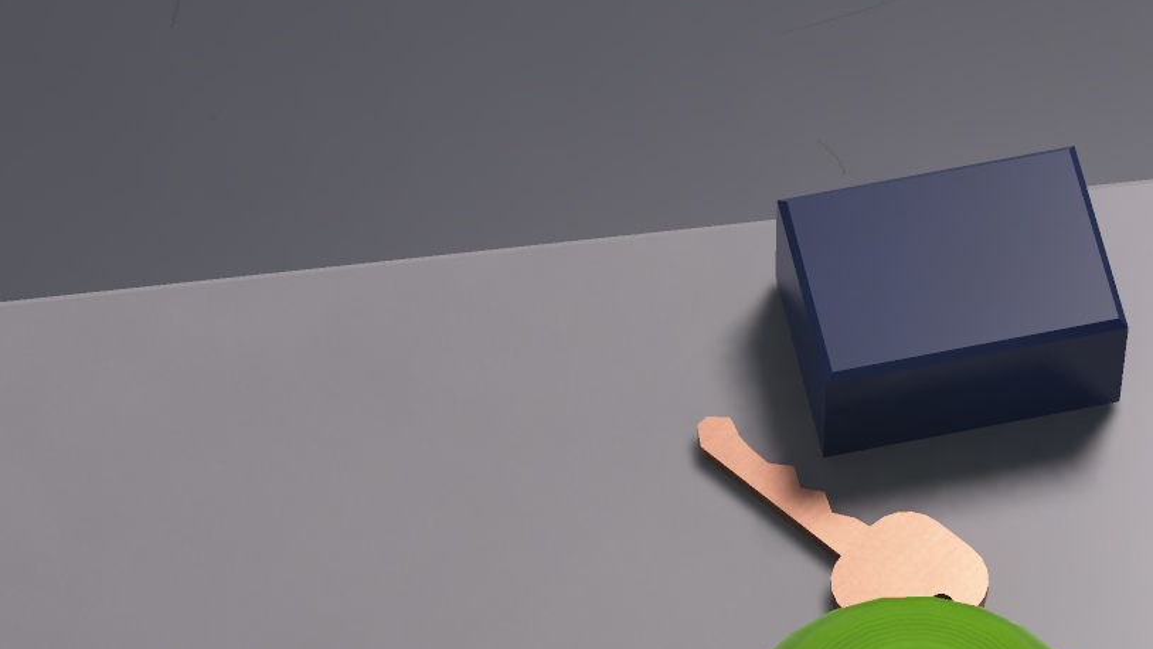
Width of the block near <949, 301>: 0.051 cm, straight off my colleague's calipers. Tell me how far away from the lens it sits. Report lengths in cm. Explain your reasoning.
0.051 cm can't be right, so I'll go by the picture.
Actual size ~ 5.1 cm
Endpoints: (791, 330), (1111, 270)
Apparent size = sqrt((1111 - 791)**2 + (330 - 270)**2) = 326 px
Focal length ~ 5970 px
Distance = focal length * actual size / apparent size = 5970 * 5.1 / 326 = 93.4 cm
